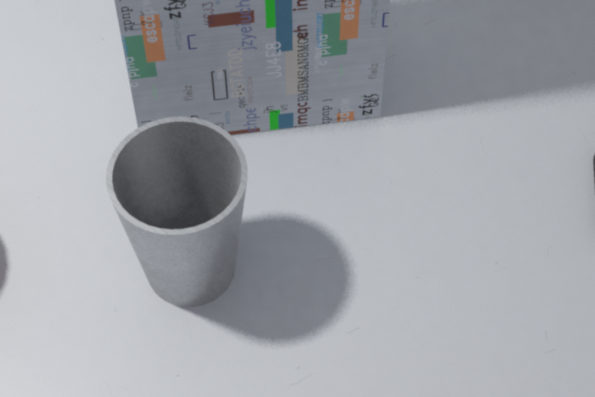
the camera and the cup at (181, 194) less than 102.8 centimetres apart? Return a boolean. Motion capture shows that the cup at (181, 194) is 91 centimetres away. True
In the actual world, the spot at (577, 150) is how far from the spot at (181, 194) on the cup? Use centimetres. 30.4 centimetres
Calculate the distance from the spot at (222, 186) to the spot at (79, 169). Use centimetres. 14.7 centimetres
